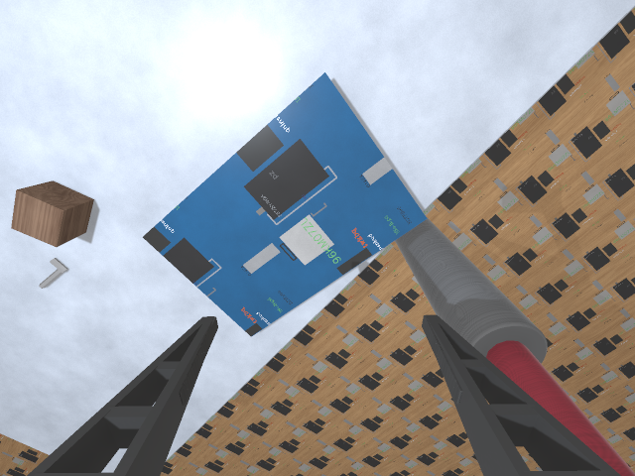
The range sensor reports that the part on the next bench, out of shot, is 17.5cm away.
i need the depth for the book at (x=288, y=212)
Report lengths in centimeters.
roughly 27.6cm

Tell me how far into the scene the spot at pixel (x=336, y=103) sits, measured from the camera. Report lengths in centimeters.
roughly 24cm

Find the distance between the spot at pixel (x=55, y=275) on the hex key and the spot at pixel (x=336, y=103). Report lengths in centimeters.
roughly 34.1cm

